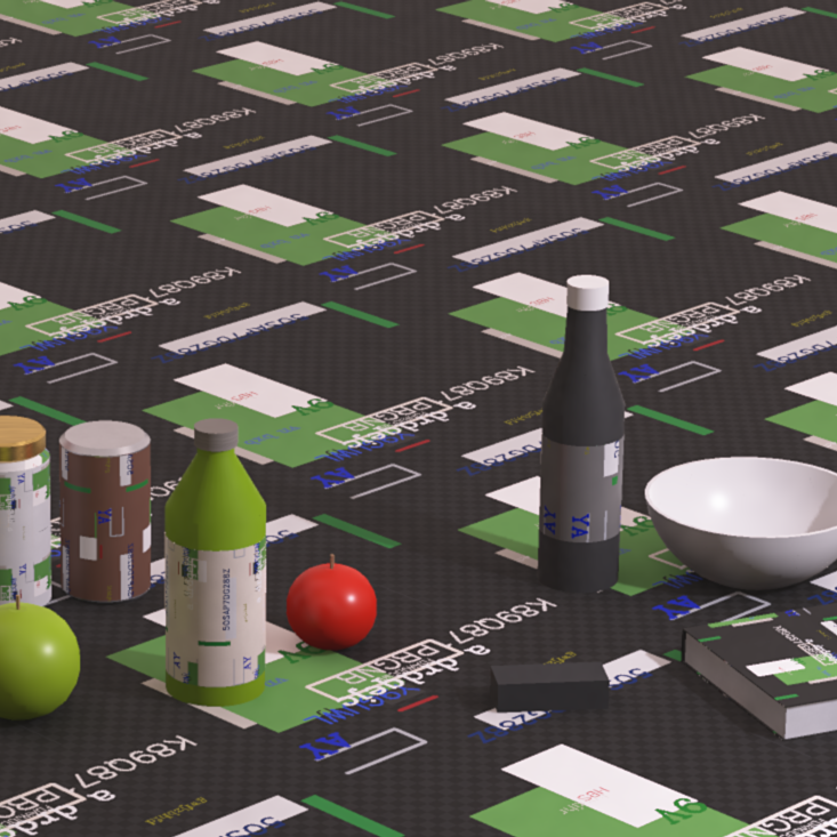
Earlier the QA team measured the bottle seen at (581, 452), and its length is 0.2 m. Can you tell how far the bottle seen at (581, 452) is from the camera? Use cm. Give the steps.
Actual span ≈ 20.0 cm, as given
Opposite edges: (577, 592), (588, 276)
Apparent span = √((588 − 577)² + (592 − 276)²) = 316 px
Focal length ≈ 4420 px
Depth = focal length × actual span ÷ apparent span = 4420 × 20.0 ÷ 316 = 279.7 cm
